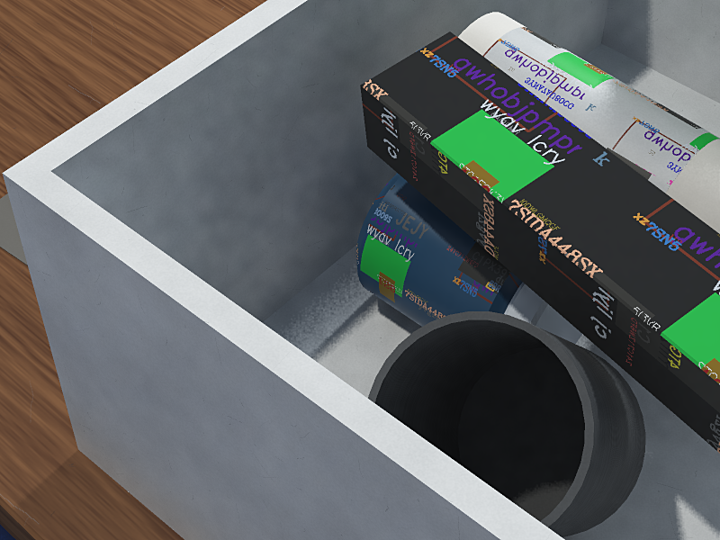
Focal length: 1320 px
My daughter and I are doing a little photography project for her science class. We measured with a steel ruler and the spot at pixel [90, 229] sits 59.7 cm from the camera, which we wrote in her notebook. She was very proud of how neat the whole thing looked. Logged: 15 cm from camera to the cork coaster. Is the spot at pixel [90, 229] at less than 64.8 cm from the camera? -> yep
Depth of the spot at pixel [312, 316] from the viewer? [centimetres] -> 85.8 cm
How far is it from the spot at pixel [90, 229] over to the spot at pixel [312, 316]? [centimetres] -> 28.1 cm
